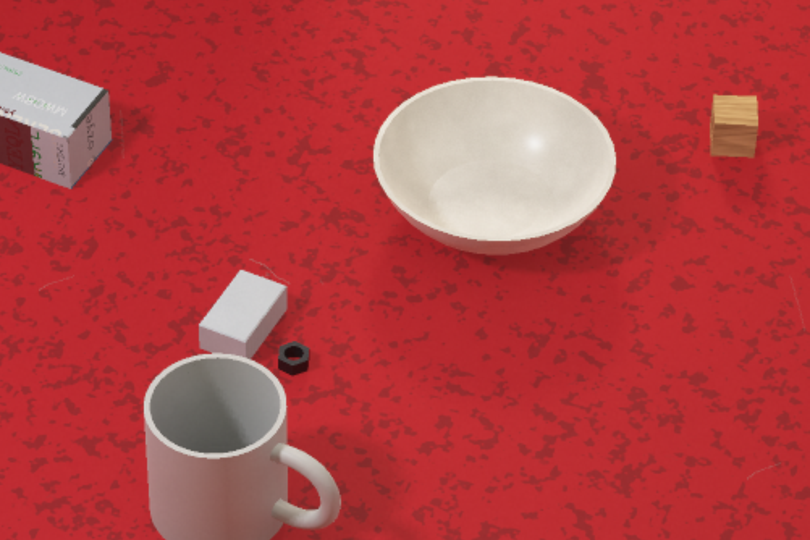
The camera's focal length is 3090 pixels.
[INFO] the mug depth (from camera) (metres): 1.53
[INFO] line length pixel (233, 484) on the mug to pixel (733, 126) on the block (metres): 0.41
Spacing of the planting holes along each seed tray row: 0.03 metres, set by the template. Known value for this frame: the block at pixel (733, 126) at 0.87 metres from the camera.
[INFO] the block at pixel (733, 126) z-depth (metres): 0.87
